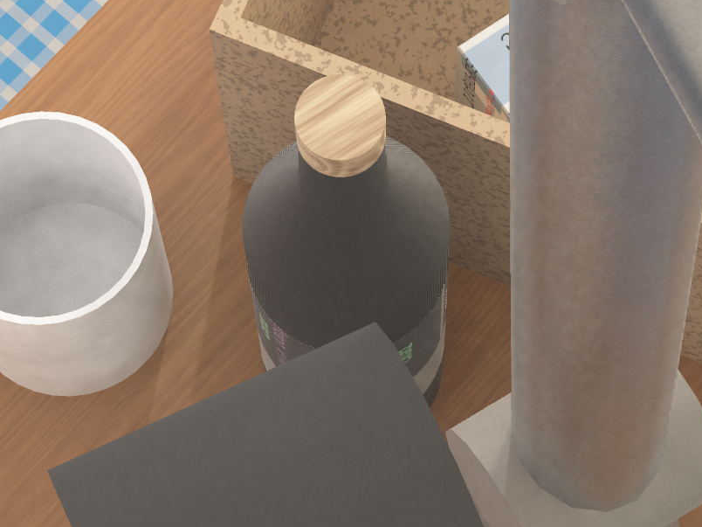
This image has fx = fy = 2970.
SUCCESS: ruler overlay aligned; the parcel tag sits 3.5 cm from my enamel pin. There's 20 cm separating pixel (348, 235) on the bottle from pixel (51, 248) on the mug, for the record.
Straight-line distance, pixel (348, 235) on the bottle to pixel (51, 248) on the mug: 20 cm.
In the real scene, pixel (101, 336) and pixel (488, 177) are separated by 12.5 cm, point to point.
